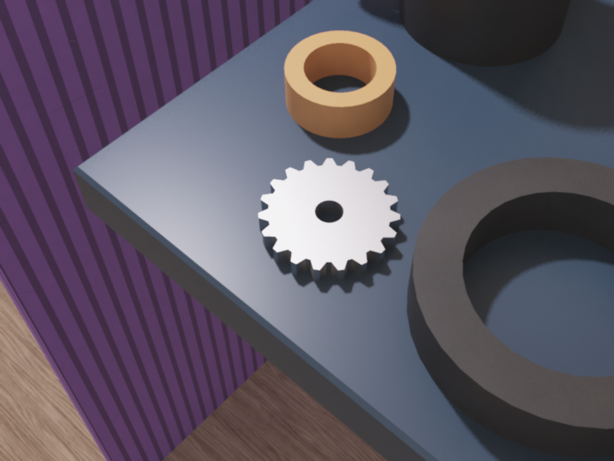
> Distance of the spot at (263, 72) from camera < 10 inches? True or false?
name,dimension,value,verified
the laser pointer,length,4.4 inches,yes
false
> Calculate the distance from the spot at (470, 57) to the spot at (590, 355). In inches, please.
The distance is about 6.1 inches.
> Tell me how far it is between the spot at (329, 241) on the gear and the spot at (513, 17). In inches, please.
Estimated: 5.4 inches.
